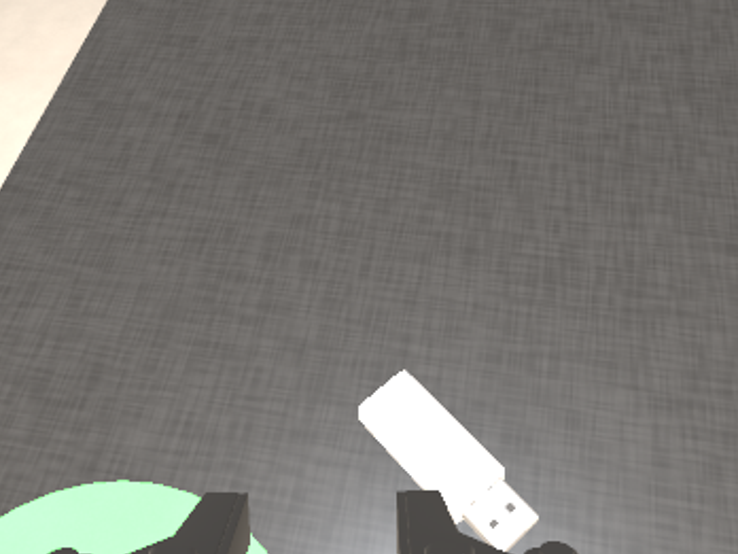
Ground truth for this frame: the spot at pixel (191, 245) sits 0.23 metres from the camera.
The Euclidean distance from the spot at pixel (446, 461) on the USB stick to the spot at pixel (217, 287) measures 0.09 metres.
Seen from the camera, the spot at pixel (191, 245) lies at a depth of 0.23 metres.
